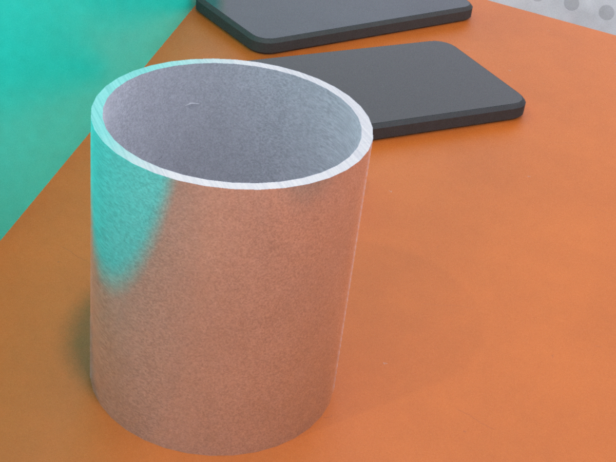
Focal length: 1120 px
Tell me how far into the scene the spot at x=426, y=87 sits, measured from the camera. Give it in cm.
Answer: about 51.8 centimetres
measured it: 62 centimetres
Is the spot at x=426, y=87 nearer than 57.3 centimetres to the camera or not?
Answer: nope
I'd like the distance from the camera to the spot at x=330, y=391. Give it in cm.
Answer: about 39.9 centimetres
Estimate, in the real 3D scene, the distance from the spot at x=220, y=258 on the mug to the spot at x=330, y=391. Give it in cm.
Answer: about 8.9 centimetres
